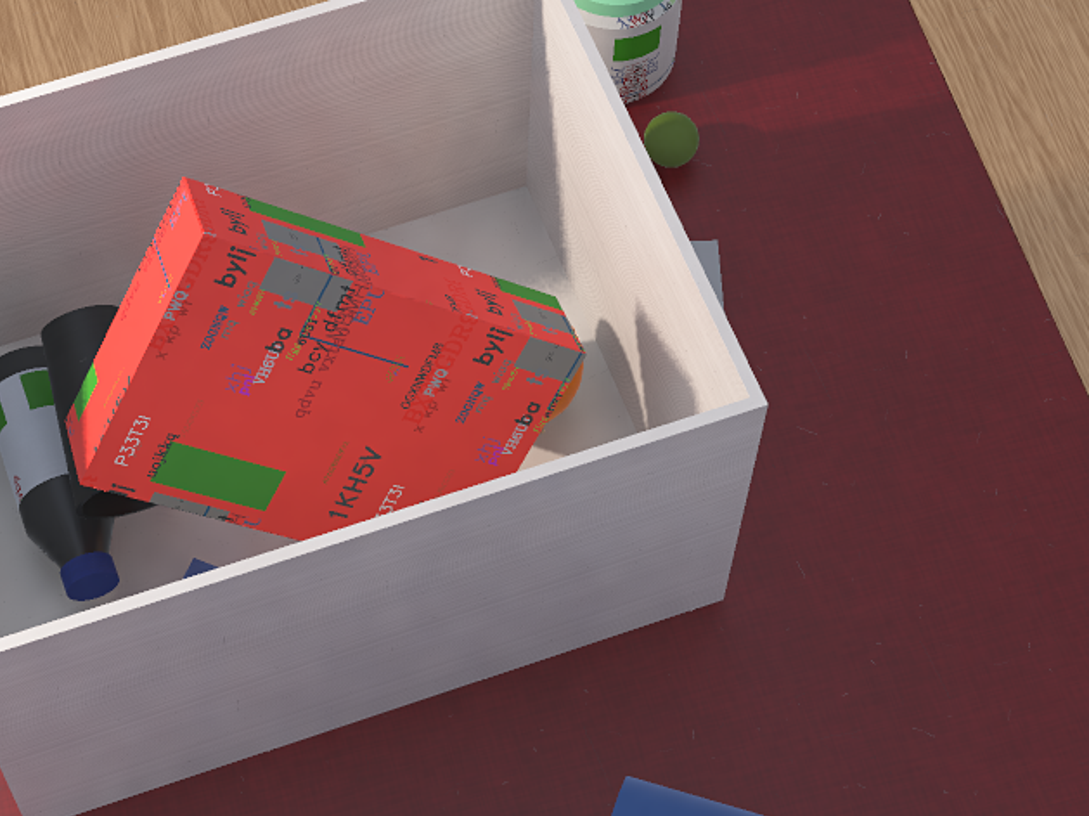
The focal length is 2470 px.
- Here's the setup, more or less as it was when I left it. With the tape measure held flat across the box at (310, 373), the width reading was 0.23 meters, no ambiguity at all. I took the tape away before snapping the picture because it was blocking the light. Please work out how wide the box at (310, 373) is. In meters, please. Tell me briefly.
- The box at (310, 373) measures 0.23 meters across.
